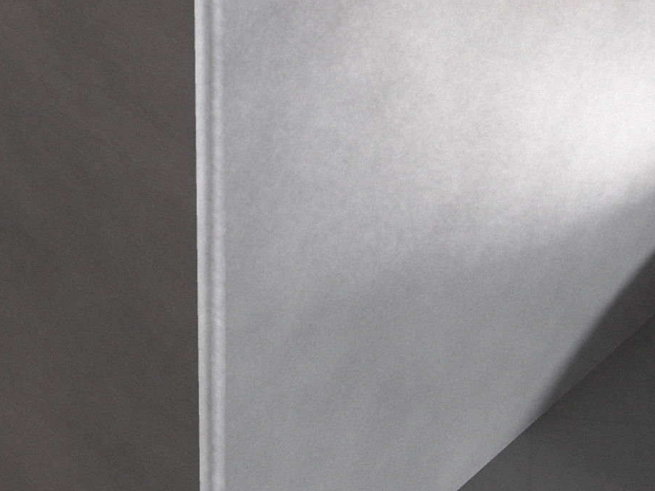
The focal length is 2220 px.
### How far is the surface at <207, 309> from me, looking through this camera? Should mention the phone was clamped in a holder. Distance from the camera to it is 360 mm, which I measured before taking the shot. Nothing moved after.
That's 360 mm.

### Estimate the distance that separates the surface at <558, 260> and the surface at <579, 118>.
Straight line: 38 mm.

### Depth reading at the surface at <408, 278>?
Depth: 404 mm.

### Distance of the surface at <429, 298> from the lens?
It's 415 mm away.

